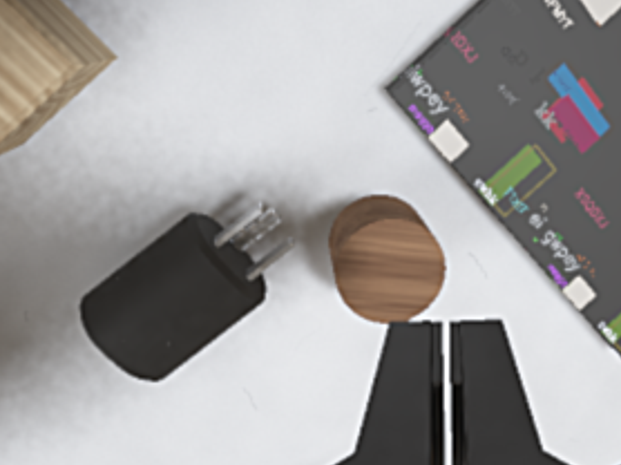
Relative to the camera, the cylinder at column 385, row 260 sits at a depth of 180 mm.
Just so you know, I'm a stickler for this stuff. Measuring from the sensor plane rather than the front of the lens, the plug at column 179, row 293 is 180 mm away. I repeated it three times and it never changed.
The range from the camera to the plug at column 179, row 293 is 180 mm.
